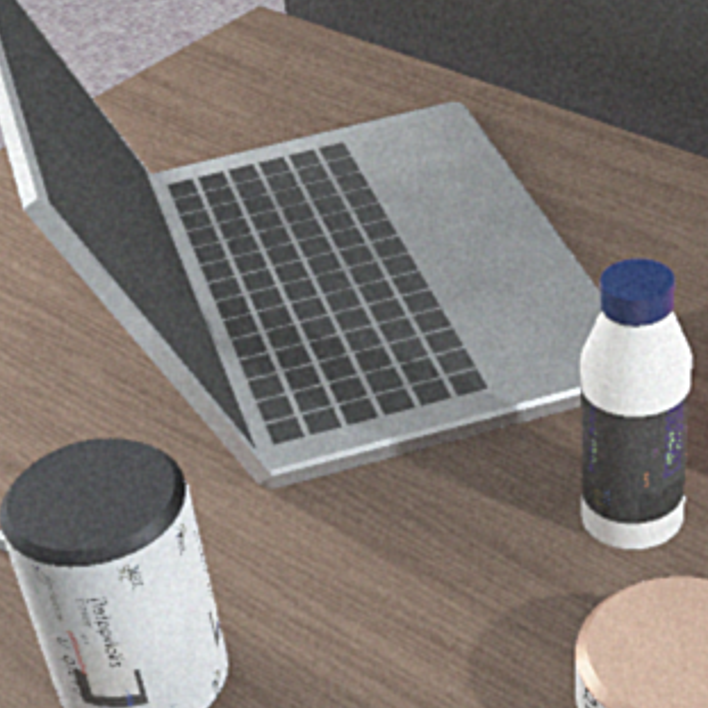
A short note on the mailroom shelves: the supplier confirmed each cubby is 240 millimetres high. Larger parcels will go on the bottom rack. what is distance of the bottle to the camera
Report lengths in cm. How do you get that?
True size ~ 4.5 cm
Edge pixels: (581, 402), (688, 402)
Size in pixels = 688 - 581 = 107 px
Focal length ~ 1640 px
Depth = focal length * true size / size in pixels = 1640 * 4.5 / 107 = 69.0 cm
